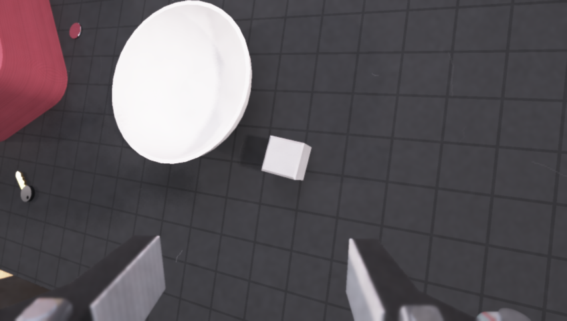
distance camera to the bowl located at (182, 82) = 25.2 centimeters
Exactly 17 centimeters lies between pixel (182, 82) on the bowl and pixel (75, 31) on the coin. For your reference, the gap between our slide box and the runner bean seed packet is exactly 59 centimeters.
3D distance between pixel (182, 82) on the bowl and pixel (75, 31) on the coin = 17 centimeters
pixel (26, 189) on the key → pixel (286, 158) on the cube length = 32.4 centimeters
